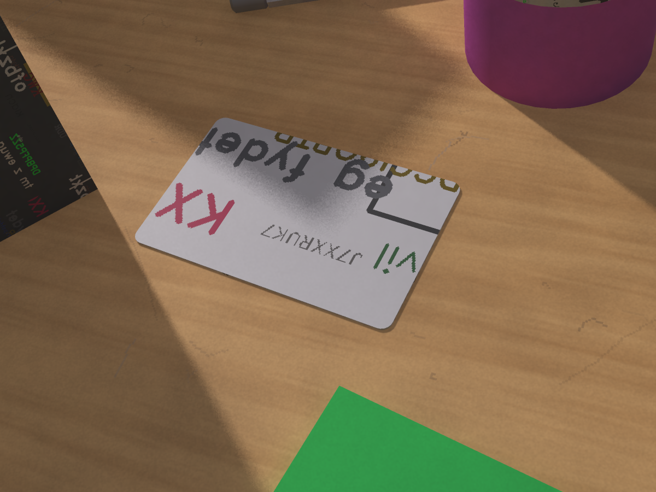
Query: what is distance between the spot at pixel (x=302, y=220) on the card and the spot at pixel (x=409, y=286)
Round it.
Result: 4 cm.
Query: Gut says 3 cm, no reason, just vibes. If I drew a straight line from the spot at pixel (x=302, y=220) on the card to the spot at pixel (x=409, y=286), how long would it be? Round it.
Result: 4 cm.
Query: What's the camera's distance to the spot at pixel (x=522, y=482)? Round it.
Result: 21 cm.
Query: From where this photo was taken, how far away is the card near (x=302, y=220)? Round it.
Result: 27 cm.
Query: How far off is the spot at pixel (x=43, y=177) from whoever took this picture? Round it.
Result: 27 cm.
